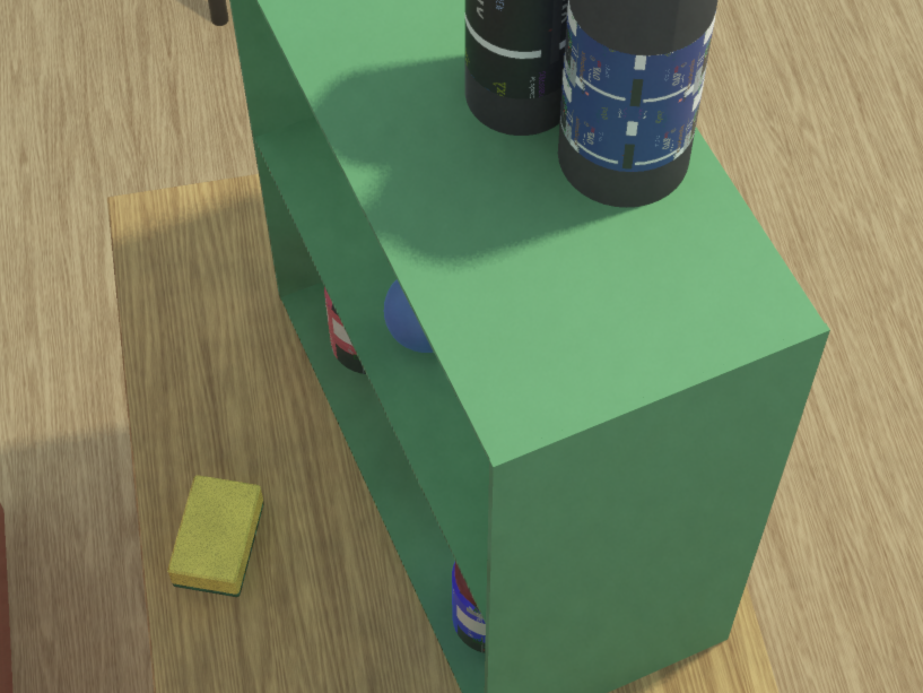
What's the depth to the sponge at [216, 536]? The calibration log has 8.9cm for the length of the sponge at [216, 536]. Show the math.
Physical span = 8.9 cm (your figure)
Opposite edges: (201, 591), (230, 480)
Span in pixels = sqrt((230 - 201)^2 + (591 - 480)^2) = 115 px
Focal length ≈ 1780 px
Distance from the camera = focal length * physical span / span in pixels = 1780 * 8.9 / 115 = 137.8 cm
